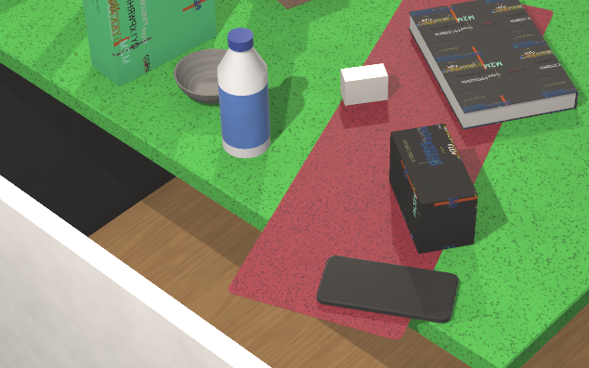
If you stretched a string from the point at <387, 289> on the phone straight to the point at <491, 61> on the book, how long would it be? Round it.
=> 0.4 meters
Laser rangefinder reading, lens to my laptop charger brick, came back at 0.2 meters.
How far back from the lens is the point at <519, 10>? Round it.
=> 2 meters
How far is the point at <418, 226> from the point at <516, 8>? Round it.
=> 0.5 meters
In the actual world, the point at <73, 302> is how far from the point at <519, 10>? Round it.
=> 0.9 meters
